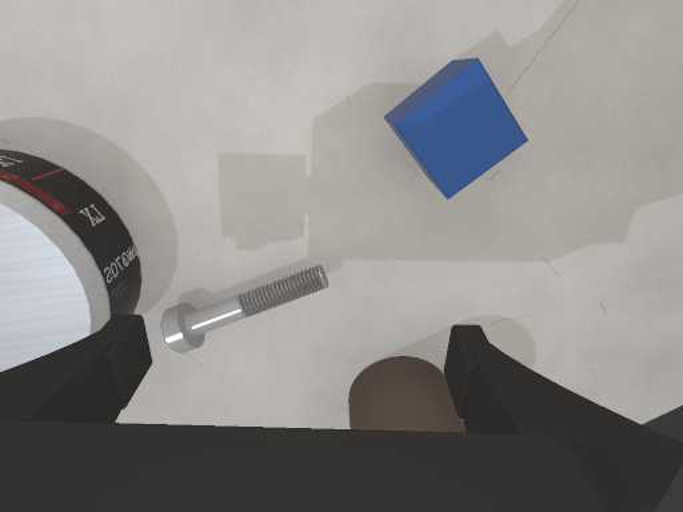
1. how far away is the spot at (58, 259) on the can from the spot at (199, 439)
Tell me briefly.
Approximately 9.7 cm.
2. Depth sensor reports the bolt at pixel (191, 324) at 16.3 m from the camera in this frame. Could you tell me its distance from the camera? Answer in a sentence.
Roughly 16.3 cm. The 16.3 m figure must have the wrong number or unit.
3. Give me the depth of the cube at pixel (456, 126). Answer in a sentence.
I'd say 12.2 cm.
